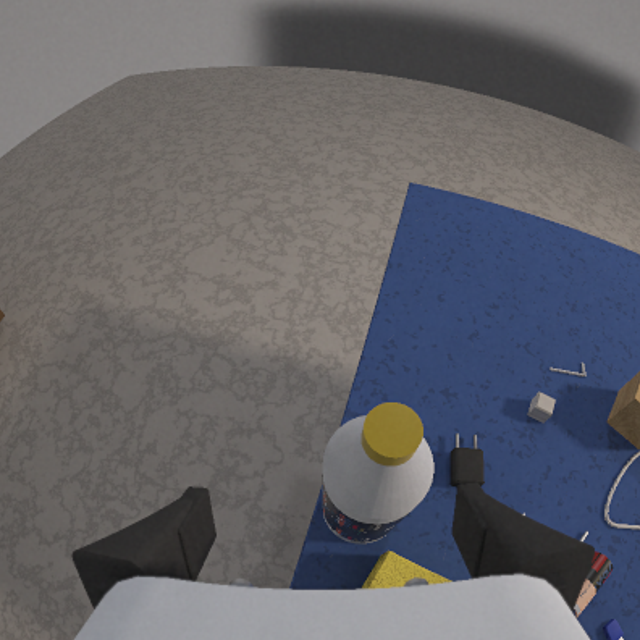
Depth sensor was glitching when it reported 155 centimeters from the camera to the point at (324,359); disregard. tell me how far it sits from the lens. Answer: 137.1 centimeters.
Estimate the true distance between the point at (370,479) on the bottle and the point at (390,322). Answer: 28 centimeters.
